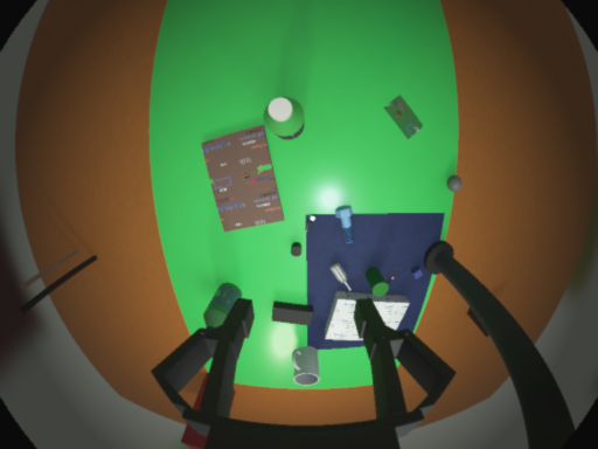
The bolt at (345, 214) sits 414 millimeters from the camera.
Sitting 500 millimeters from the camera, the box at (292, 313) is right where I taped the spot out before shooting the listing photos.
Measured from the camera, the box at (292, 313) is 500 millimeters away.
